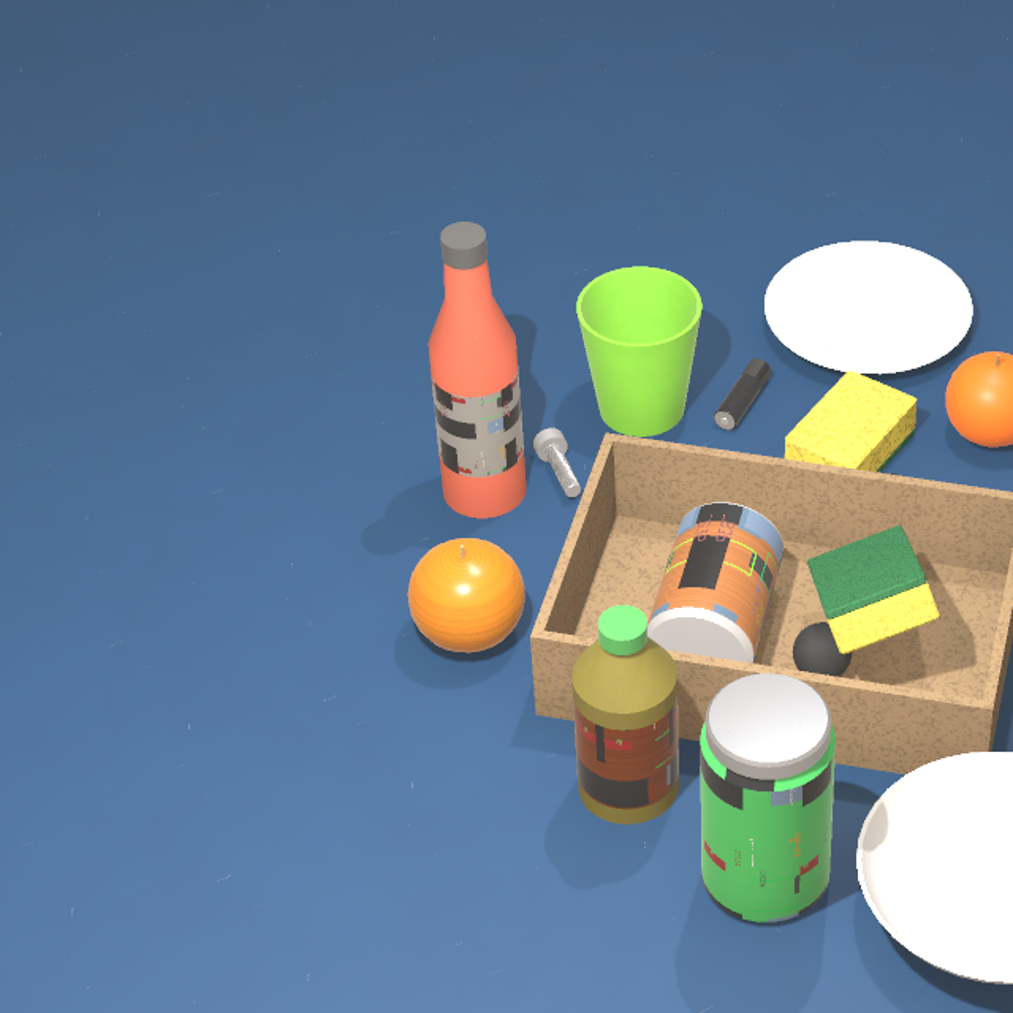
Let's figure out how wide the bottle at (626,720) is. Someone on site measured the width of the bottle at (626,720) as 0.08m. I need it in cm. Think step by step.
Physical span = 8.0 cm (as stated)
Answer: 8.0 cm
